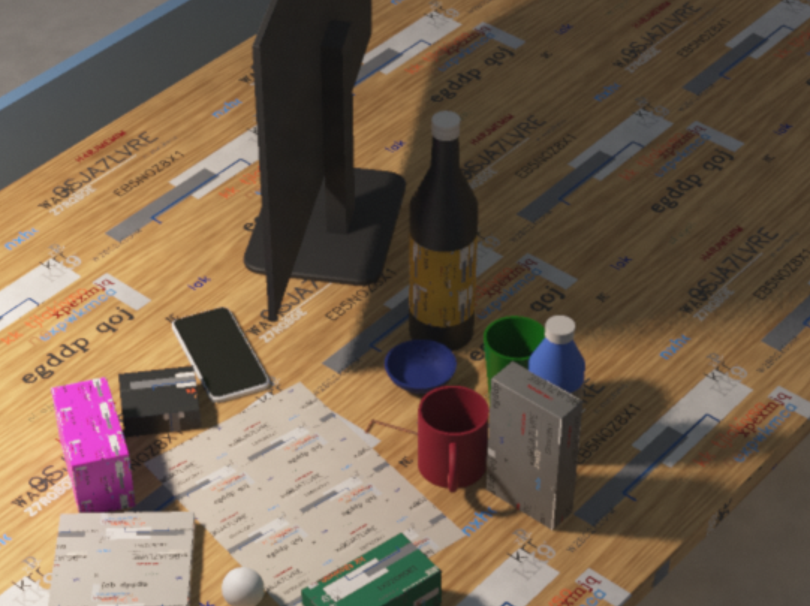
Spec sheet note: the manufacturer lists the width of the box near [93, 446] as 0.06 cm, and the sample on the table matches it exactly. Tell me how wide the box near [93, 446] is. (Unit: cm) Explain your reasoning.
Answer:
0.06 cm can't be right, so I'll go by the picture.
Depth ≈ 203.2 cm
Edge pixels: (63, 454), (123, 439)
Span in the image = √((123 − 63)² + (454 − 439)²) = 62 px
Focal length ≈ 1960 px
True span = depth × span in the image ÷ focal length = 203.2 × 62 ÷ 1960 = 6.4 cm
